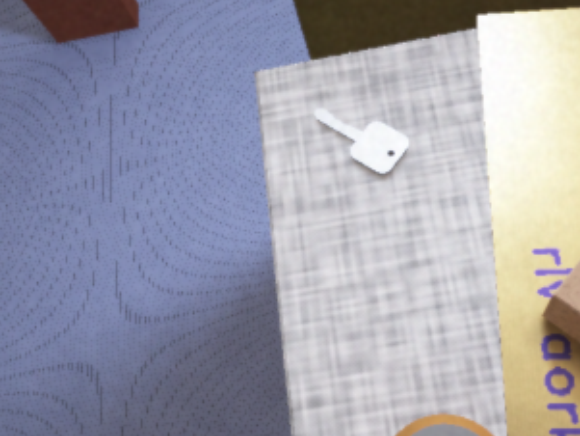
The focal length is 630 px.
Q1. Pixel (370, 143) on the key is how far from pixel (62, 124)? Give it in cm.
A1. Approx. 132.2 cm.

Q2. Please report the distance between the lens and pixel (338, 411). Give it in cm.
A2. Approx. 26.6 cm.

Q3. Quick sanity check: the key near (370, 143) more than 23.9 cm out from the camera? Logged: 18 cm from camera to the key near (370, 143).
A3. Nope.

